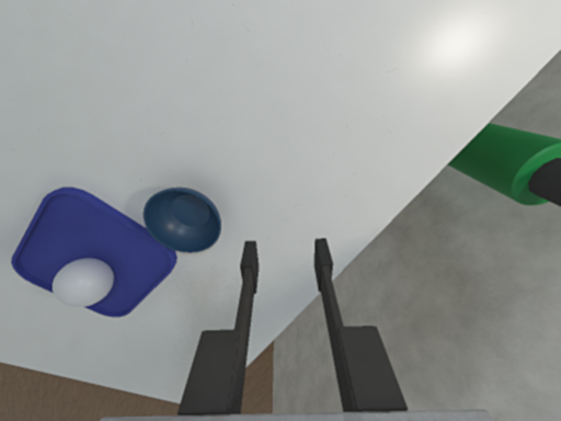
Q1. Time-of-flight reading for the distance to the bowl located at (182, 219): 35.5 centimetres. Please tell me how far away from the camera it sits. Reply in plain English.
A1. It's 35.5 centimetres, as stated.

